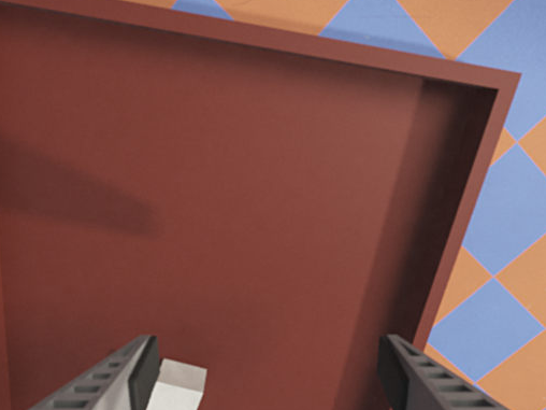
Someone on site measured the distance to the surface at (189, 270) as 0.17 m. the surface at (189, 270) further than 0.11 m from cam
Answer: yes
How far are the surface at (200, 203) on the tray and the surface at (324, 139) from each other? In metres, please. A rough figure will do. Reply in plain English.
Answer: Straight-line distance, the surface at (200, 203) on the tray to the surface at (324, 139): 0.06 m.
